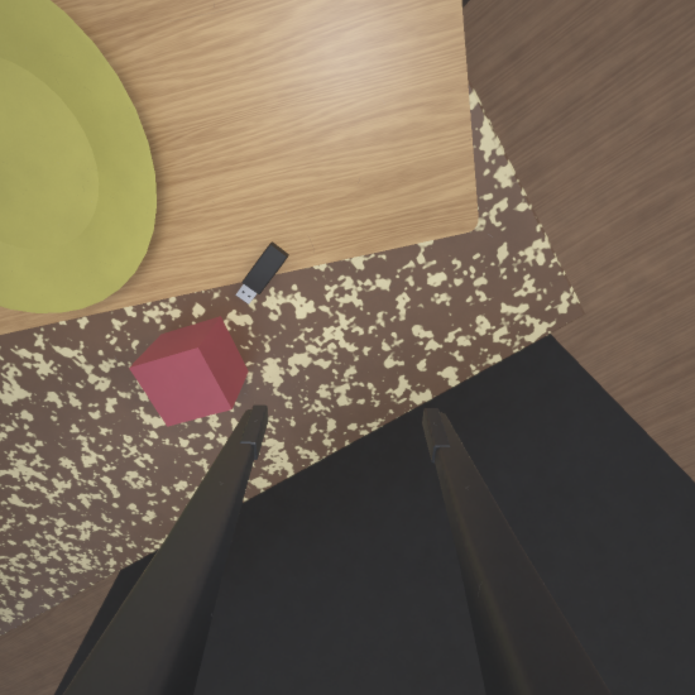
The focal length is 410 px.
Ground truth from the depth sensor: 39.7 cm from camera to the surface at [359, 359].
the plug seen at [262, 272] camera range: 34.6 cm.
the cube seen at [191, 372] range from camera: 33.3 cm.
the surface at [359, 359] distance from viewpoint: 39.7 cm.
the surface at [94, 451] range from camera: 45.6 cm.
